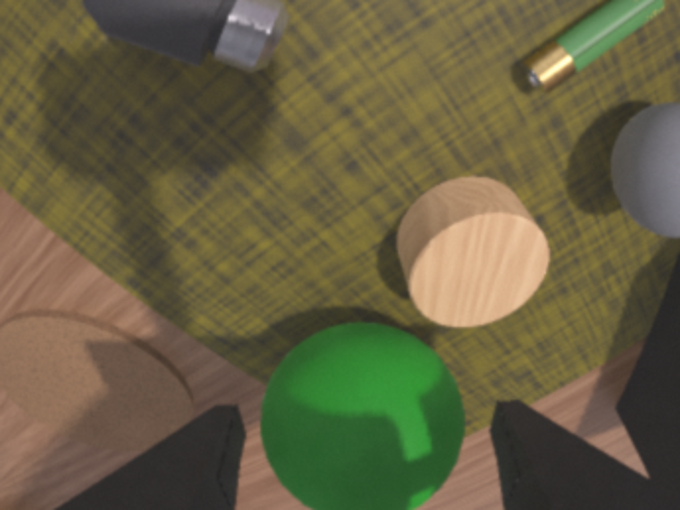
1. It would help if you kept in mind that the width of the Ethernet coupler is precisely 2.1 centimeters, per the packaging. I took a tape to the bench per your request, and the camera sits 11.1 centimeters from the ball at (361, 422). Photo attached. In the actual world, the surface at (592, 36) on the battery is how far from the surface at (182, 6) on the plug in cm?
9.2 centimeters
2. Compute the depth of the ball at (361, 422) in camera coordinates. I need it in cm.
11.1 centimeters
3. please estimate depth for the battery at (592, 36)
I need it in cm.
9.3 centimeters
